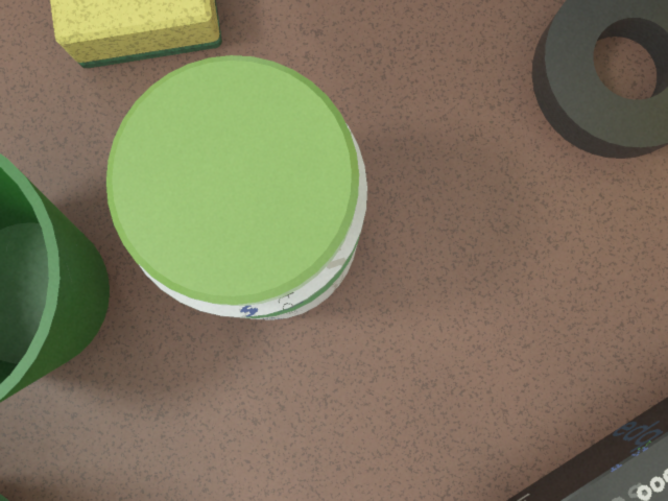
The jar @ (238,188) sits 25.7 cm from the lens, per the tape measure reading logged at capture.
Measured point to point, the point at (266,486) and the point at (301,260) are 19.3 cm apart.
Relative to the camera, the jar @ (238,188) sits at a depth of 25.7 cm.
